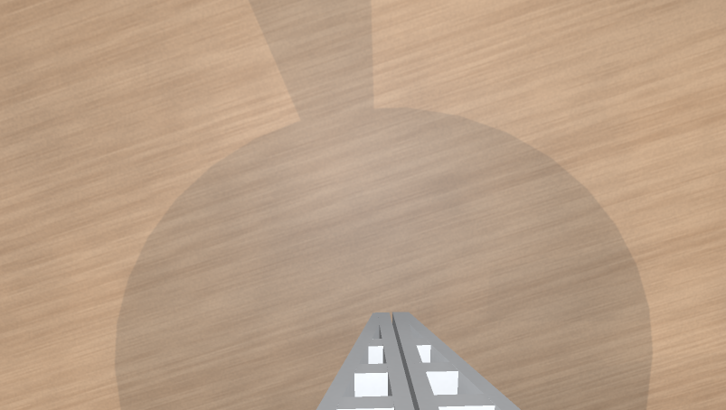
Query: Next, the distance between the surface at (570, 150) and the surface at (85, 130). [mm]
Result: 131 millimeters
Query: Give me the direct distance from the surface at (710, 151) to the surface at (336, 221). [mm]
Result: 105 millimeters
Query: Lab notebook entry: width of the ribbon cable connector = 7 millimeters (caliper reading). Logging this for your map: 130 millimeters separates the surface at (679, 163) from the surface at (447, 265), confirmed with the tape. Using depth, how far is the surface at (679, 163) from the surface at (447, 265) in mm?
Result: 130 millimeters
